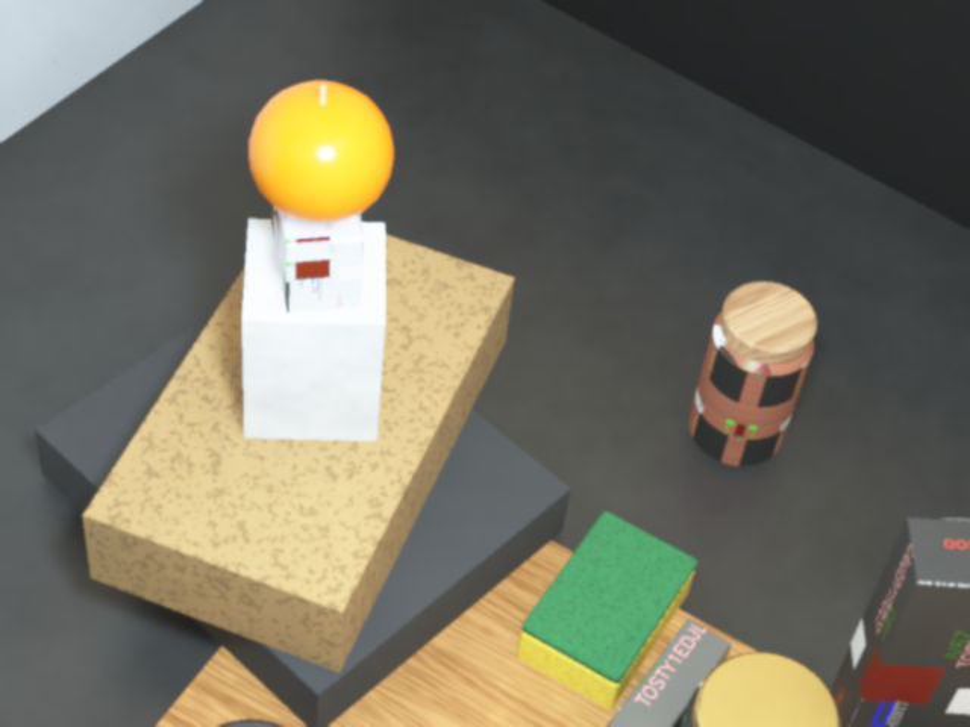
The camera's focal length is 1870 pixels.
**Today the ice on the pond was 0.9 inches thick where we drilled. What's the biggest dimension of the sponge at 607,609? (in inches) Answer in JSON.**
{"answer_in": 4}

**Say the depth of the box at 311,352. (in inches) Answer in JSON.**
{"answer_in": 38.5}

